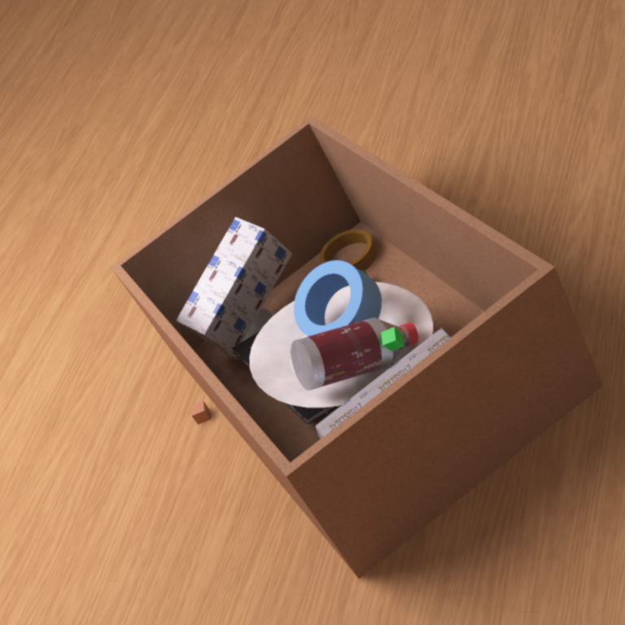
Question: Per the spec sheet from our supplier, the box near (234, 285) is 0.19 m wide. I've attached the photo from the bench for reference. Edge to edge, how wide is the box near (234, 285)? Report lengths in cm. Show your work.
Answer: Real size = 19.0 cm (as stated)
Answer: 19.0 cm
